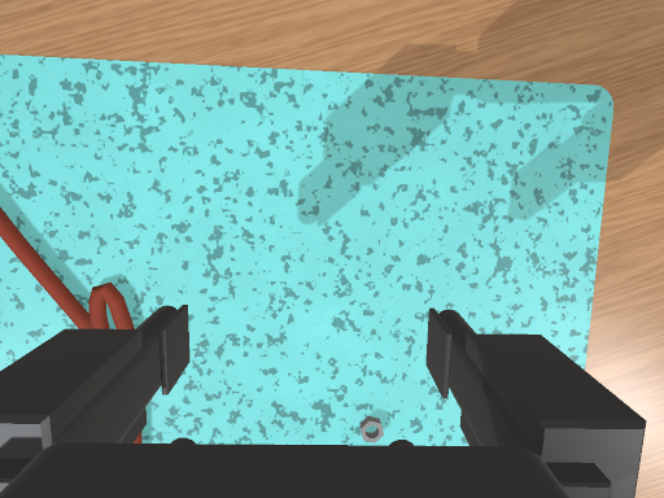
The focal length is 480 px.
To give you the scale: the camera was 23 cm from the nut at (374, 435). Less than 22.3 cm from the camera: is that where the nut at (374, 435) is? no
